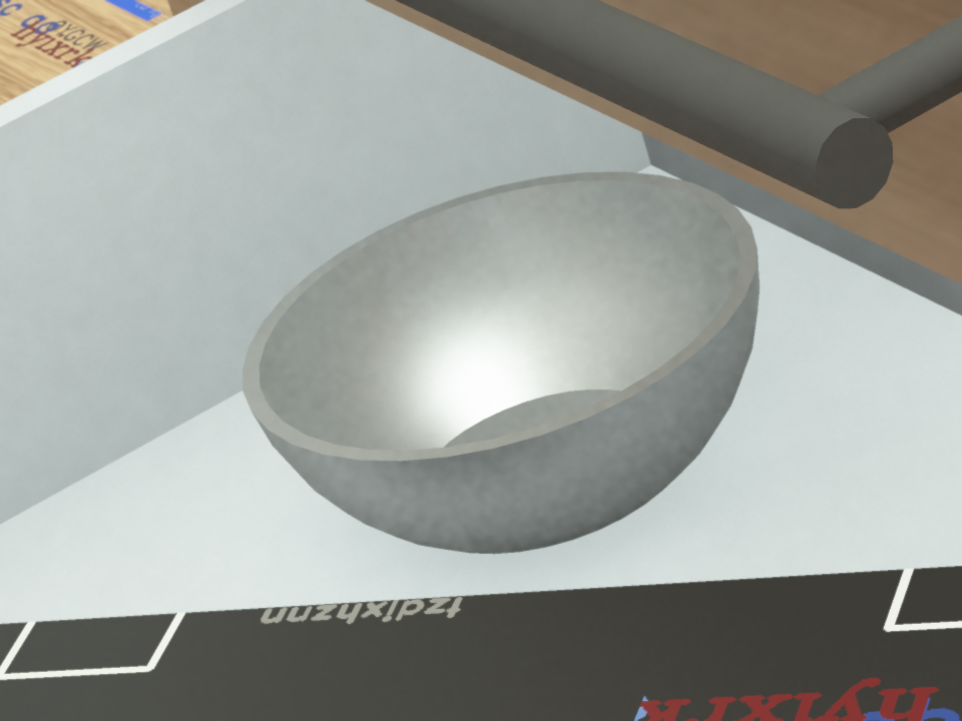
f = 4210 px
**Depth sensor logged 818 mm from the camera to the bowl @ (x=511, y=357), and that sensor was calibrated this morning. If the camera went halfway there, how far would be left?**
409 mm

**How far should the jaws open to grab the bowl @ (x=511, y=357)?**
92 mm

